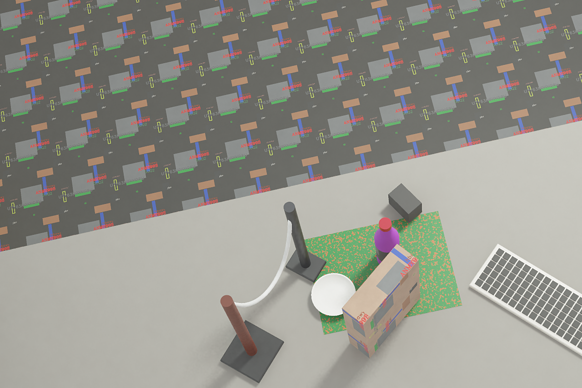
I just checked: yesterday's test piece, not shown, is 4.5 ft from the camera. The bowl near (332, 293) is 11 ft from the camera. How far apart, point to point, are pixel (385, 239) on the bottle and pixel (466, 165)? 1.4 ft.
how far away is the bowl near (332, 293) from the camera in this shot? 11 ft.
